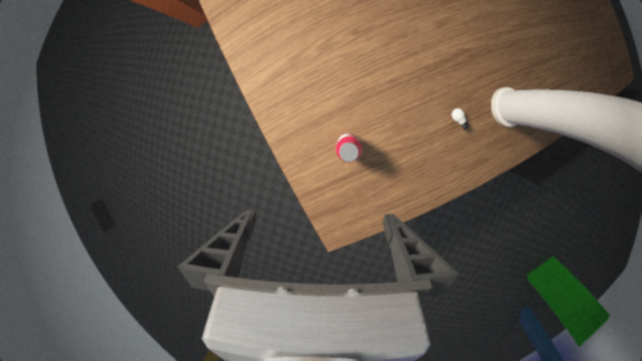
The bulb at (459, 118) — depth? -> 0.391 m.
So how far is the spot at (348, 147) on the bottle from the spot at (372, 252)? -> 1.314 m.
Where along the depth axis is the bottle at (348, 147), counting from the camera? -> 0.359 m.
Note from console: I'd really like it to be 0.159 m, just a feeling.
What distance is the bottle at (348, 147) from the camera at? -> 0.359 m.
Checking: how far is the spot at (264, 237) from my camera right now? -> 1.577 m.
